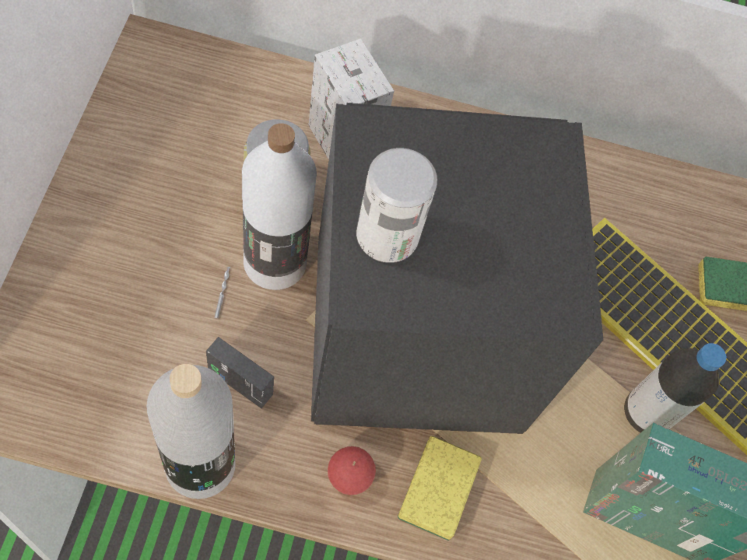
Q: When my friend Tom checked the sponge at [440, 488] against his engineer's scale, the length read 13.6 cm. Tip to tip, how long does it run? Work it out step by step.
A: Actual size ≈ 13.6 cm (your figure)
There's nothing to calculate: the length is 13.6 cm.
